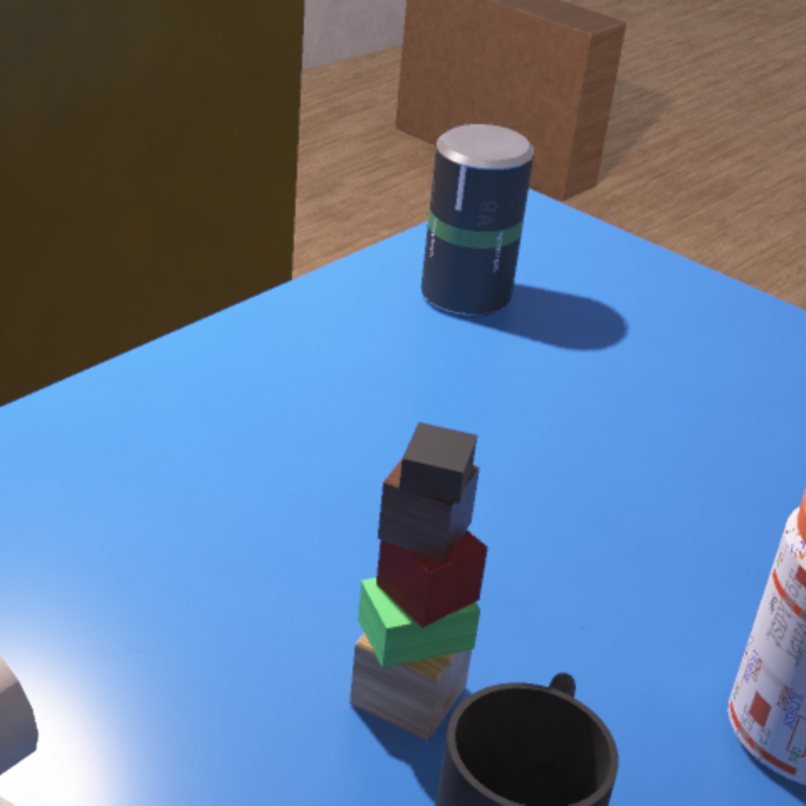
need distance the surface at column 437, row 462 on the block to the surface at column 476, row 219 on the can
about 15 inches
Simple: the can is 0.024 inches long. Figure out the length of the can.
It looks closer to 5 inches, so I'd double-check that 0.024 inches.
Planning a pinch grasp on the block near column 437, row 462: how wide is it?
about 1 inch
